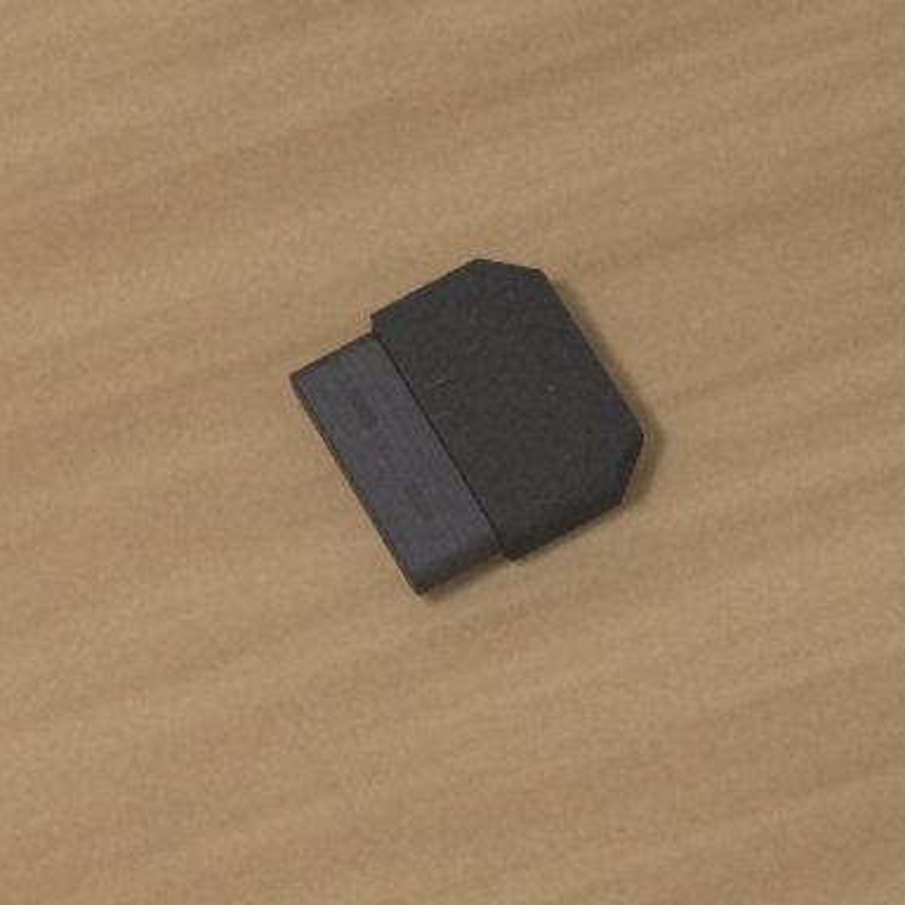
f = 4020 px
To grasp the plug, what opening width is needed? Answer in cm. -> 3.3 cm
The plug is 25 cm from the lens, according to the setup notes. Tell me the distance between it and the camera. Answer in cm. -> 25 cm
